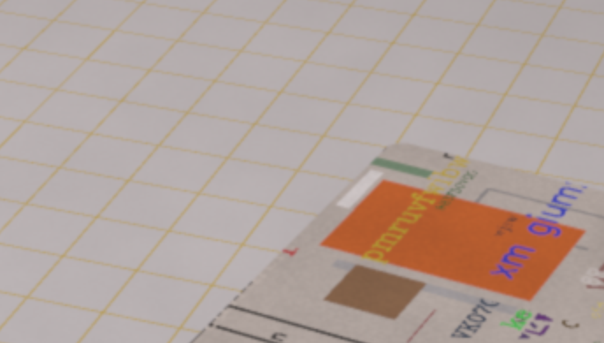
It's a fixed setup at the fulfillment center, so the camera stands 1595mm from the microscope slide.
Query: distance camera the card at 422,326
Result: 334mm.
